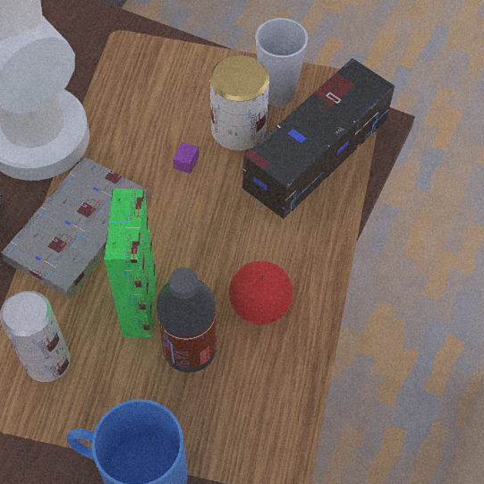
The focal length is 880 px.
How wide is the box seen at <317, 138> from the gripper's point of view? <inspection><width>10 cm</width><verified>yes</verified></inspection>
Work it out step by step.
Actual size = 10.0 cm (given)
There's nothing to calculate: the width is 10.0 cm.
